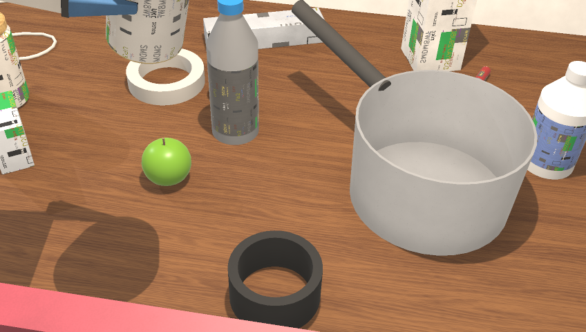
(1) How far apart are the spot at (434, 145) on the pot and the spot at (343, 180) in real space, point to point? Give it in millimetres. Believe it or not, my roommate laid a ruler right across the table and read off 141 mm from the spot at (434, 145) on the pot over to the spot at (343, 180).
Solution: 141
